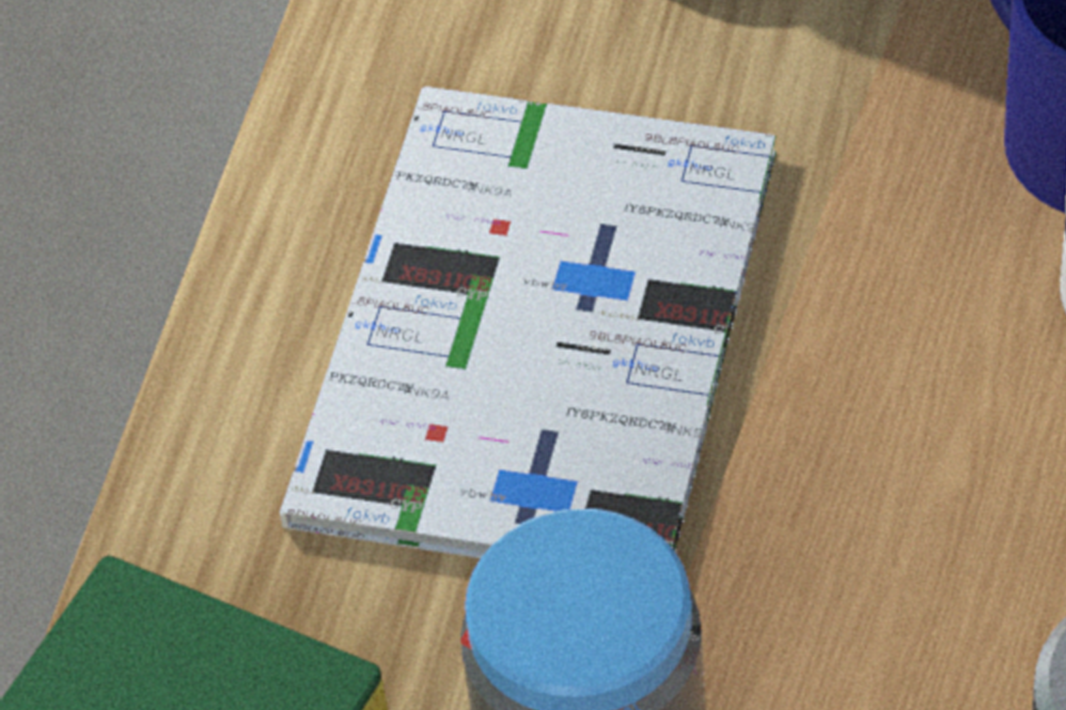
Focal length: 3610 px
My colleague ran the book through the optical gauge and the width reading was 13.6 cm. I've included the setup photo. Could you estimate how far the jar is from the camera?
That's 106.2 cm.
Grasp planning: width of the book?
13.6 cm wide.
